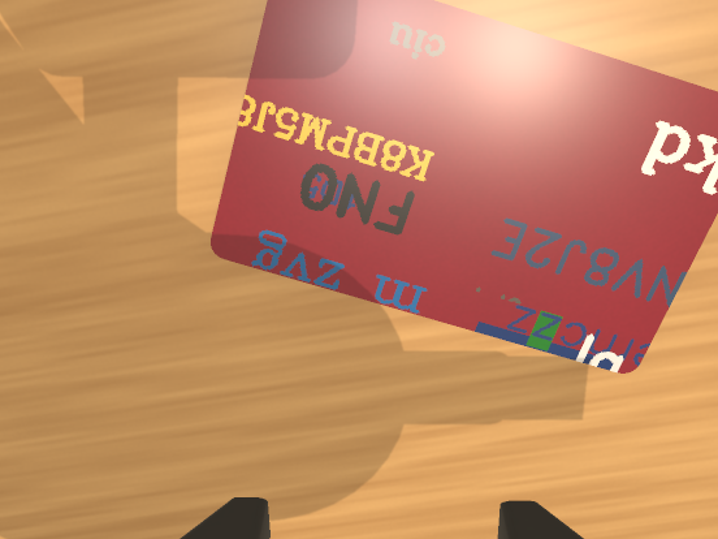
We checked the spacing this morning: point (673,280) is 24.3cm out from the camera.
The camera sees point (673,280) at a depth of 24.3cm.
